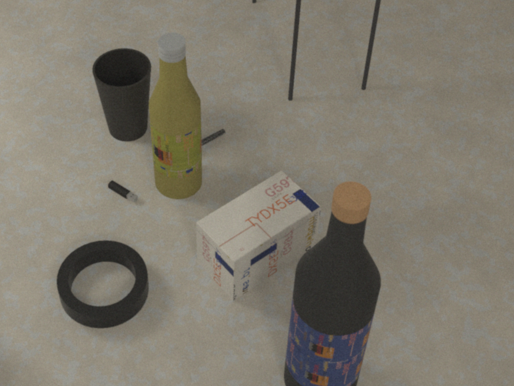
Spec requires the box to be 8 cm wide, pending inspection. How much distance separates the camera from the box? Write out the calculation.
Physical span ≈ 9.9 cm
Edges: (235, 198), (281, 268)
Span in pixels = √((281 − 235)² + (268 − 198)²) = 84 px
Focal length ≈ 880 px
Distance = focal length × physical span / span in pixels = 880 × 9.9 / 84 = 103.7 cm
